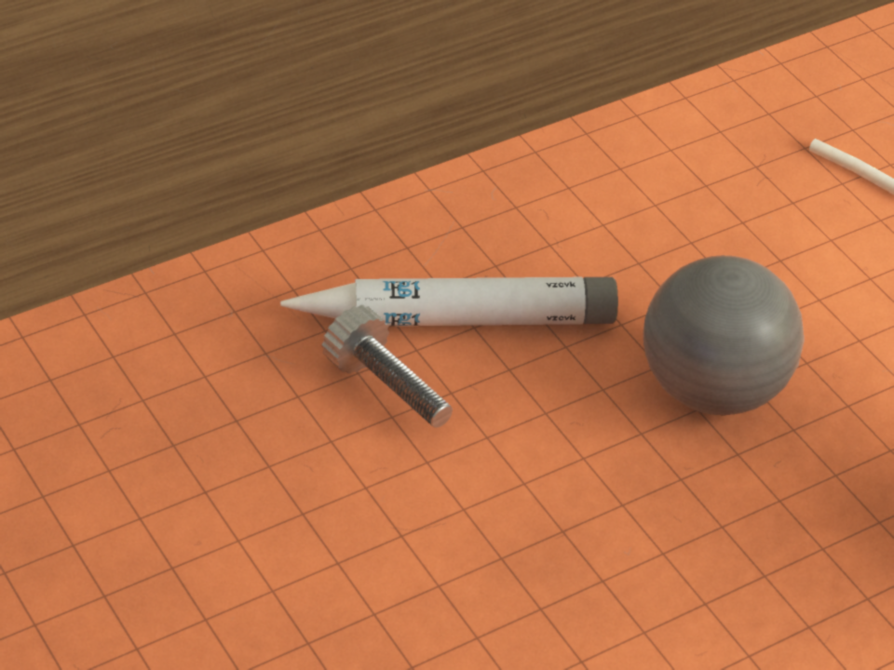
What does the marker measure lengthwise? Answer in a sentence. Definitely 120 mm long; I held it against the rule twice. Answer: Along its longest axis, the marker measures 120 mm.
